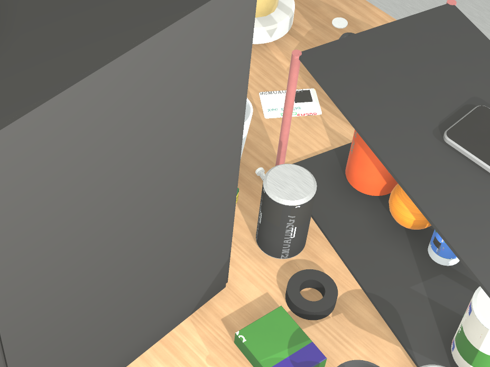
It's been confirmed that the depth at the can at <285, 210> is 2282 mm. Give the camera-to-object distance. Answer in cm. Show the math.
Depth = 228.2 cm (from the question)
So the depth is 228.2 cm.
